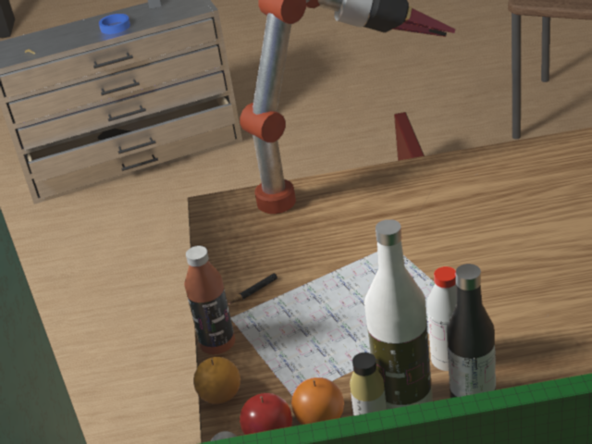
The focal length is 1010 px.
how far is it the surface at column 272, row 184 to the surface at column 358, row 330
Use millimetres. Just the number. 360
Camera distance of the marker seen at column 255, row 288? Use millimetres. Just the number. 1599
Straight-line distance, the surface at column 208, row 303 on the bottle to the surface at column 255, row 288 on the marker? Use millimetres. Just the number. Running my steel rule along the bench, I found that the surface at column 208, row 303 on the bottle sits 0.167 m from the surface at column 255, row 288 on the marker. 167
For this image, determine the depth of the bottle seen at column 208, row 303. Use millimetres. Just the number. 1441
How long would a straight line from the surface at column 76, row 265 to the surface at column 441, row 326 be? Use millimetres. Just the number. 1823
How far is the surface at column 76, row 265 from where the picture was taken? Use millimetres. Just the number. 2980
